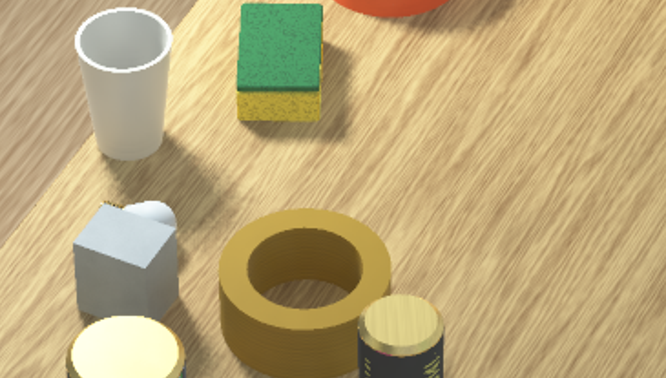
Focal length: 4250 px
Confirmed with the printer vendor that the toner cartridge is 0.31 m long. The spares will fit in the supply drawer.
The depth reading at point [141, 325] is 2.65 m.
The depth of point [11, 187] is 3.79 m.
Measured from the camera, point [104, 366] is 2.63 m away.
